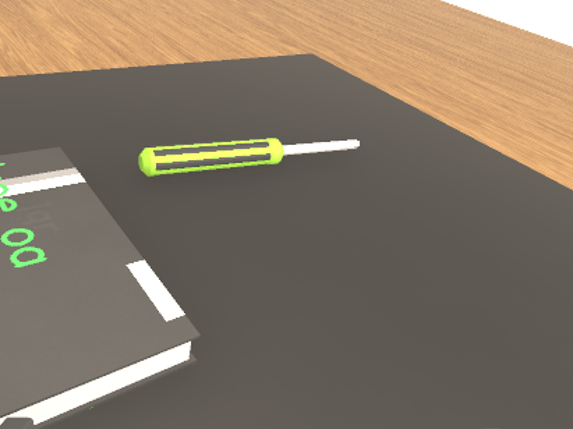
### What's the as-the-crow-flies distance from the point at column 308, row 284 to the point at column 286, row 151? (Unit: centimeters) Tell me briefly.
Roughly 9.5 cm in a straight line.

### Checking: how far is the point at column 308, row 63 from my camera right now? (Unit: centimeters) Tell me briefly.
43.6 cm from the camera.

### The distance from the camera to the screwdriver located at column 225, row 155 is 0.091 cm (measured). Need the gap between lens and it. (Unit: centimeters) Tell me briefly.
0.091 cm can't be right. It looks like about 25.4 cm.

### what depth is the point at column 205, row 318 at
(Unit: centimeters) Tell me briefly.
The depth is 17.8 cm.

